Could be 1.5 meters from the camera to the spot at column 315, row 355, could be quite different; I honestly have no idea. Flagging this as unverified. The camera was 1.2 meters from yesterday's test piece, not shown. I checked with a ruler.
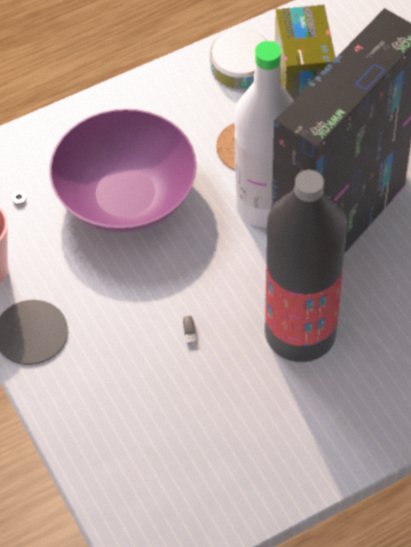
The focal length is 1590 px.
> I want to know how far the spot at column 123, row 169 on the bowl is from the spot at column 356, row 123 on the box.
around 0.41 meters
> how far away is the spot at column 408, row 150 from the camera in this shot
around 1.99 meters
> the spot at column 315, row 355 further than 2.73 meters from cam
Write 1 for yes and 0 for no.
0
